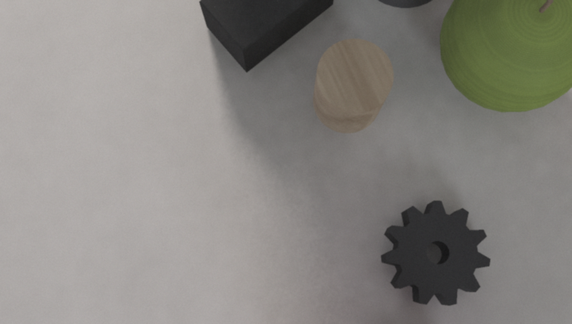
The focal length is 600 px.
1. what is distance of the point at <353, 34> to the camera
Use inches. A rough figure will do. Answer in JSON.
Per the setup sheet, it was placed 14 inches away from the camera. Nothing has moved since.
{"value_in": 14}
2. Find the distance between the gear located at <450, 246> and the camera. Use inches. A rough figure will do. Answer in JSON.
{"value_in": 12}
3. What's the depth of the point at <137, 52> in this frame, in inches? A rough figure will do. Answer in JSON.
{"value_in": 14}
